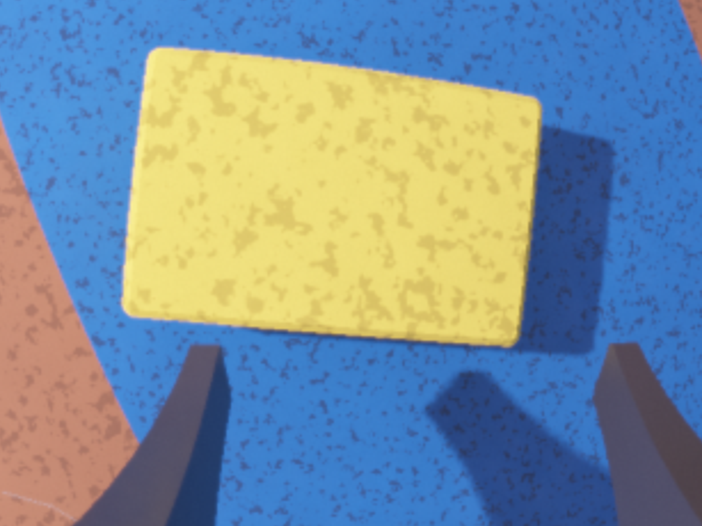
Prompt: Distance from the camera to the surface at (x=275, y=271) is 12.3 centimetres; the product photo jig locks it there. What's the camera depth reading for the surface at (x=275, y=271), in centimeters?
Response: I'll go with the given 12.3 centimetres.

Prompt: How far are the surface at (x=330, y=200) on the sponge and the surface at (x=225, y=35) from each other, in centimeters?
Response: It comes to 4.9 centimetres.

